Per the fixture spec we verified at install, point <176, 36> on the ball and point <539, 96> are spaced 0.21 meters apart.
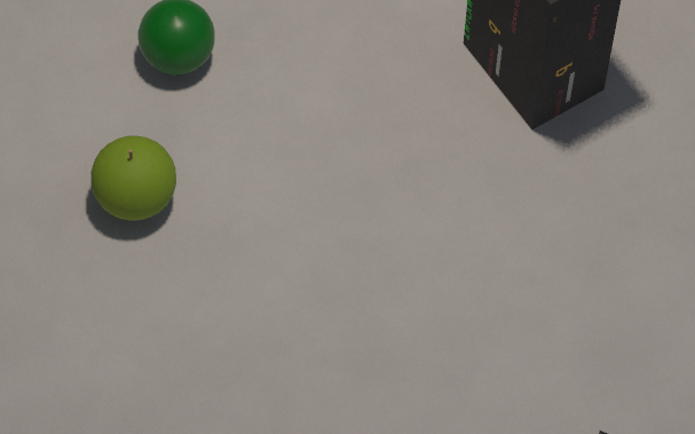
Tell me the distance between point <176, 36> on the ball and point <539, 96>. Point <176, 36> on the ball and point <539, 96> are 0.21 meters apart.
